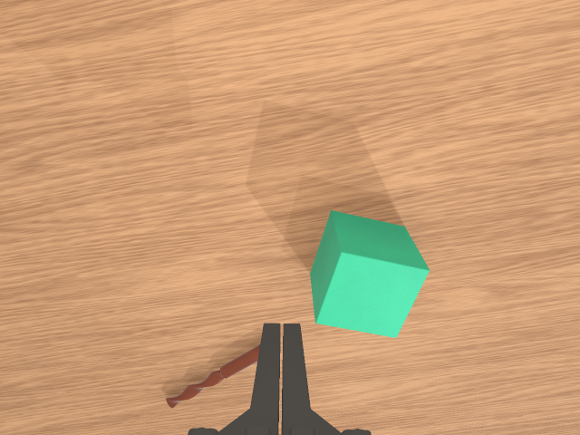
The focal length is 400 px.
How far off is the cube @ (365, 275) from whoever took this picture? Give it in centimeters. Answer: 22
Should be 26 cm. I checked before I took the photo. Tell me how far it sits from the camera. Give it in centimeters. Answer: 26
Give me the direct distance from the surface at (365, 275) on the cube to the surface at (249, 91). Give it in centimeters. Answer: 14.3
